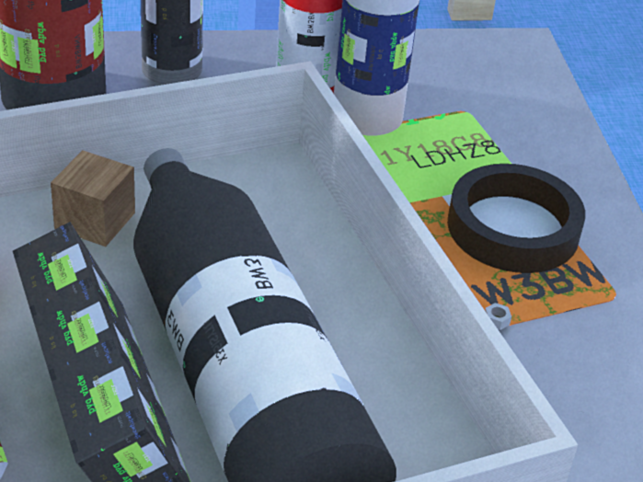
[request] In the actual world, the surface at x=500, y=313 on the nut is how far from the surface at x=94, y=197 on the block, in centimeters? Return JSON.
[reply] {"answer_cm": 29.5}
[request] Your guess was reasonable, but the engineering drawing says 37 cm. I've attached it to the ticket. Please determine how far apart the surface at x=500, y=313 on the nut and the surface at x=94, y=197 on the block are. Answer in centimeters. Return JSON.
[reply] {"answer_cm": 37}
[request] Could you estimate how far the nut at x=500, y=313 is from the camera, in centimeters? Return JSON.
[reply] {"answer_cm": 108.1}
